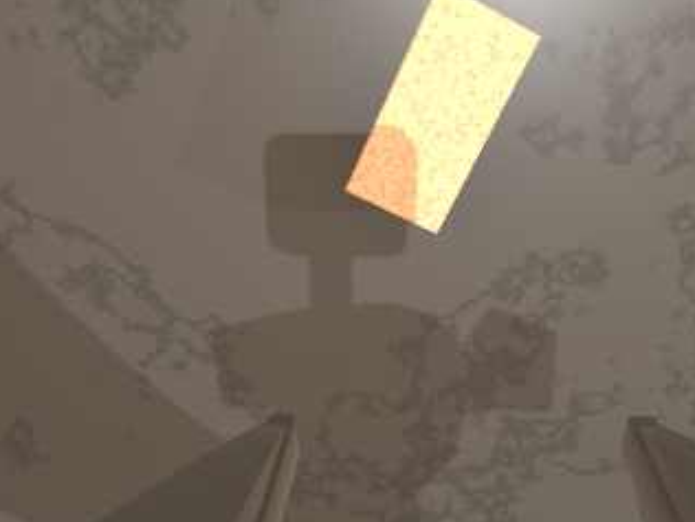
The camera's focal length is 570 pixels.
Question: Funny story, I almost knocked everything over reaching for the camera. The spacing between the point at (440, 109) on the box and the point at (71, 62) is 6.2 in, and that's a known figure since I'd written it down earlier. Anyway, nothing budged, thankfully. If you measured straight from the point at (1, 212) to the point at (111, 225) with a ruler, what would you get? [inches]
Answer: 1.9 in

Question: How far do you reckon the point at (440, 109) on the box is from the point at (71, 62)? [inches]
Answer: 6.2 in

